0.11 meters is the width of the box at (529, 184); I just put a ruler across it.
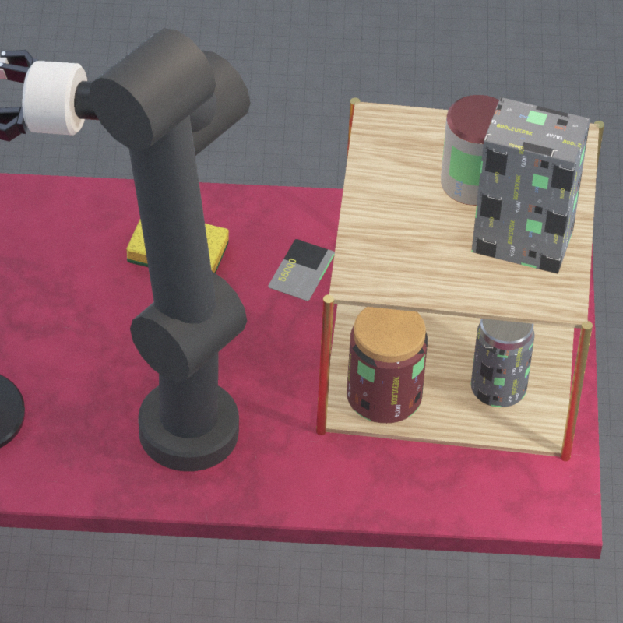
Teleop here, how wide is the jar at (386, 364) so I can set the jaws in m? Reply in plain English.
0.09 meters wide.
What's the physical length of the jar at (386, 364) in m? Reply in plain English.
0.14 meters end to end.
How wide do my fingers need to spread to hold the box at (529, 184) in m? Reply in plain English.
0.11 meters
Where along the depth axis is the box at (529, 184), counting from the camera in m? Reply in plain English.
The camera is 3.22 meters from the box at (529, 184).
